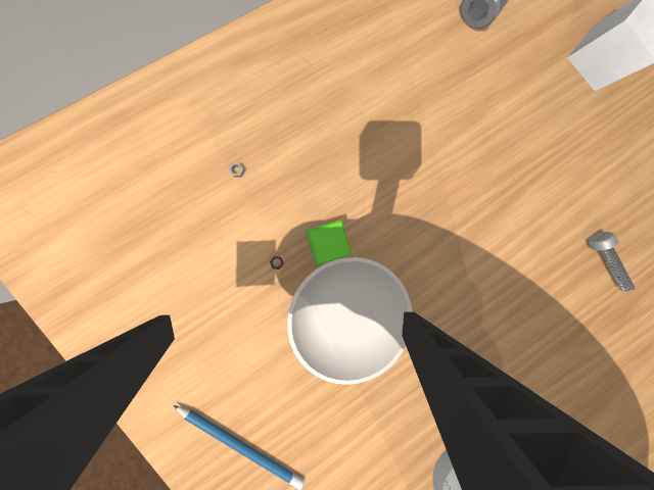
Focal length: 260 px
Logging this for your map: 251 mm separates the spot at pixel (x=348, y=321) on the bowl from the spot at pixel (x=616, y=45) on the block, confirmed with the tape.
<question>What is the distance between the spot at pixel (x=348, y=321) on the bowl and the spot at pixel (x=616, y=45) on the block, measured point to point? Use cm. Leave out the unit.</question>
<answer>25.1</answer>
